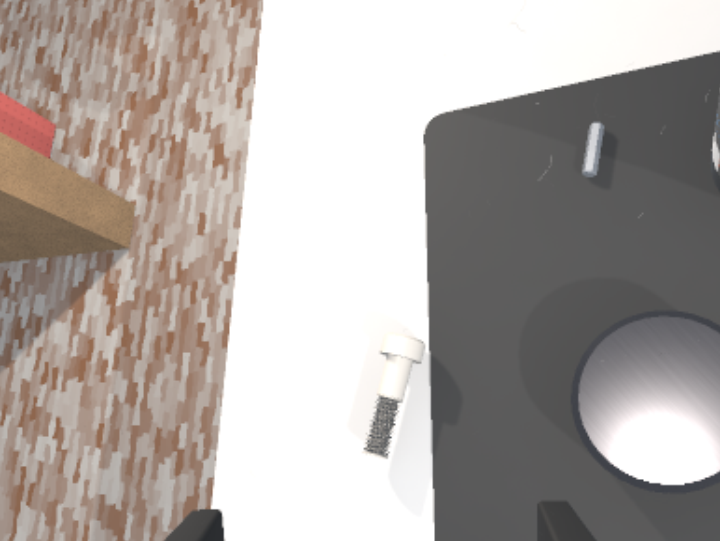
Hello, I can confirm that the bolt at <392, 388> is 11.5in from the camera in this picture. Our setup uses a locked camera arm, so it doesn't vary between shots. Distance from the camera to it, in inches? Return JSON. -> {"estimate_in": 11.5}
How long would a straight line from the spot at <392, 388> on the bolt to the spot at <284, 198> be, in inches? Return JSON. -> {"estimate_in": 5.4}
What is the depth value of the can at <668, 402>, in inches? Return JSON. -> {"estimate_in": 9}
